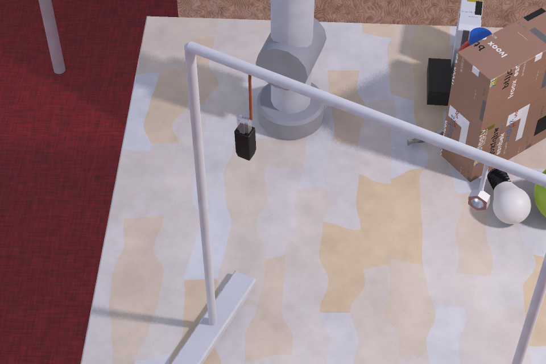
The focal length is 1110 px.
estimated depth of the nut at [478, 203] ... 932 mm
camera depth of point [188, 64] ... 992 mm
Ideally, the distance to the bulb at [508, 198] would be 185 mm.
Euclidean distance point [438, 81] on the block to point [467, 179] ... 164 mm
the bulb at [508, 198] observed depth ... 1398 mm
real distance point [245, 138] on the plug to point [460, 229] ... 495 mm
